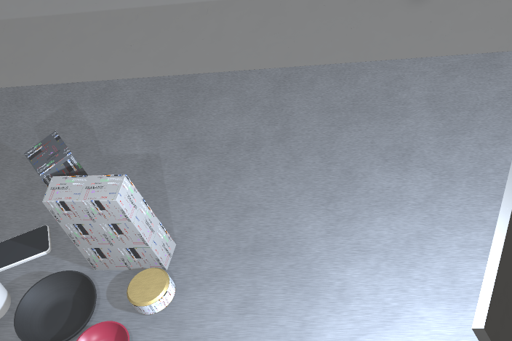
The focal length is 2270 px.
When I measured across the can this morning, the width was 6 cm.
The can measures 6 cm across.
